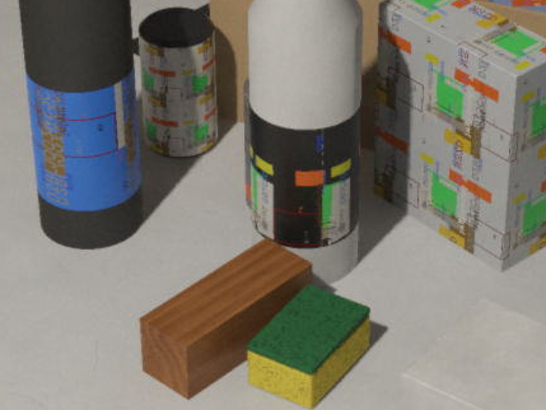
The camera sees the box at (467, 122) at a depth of 1.56 m.
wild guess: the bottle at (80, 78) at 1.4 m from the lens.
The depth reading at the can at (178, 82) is 1.69 m.
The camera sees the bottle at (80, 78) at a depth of 1.54 m.
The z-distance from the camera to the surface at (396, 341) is 1.53 m.
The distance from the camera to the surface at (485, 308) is 1.5 m.
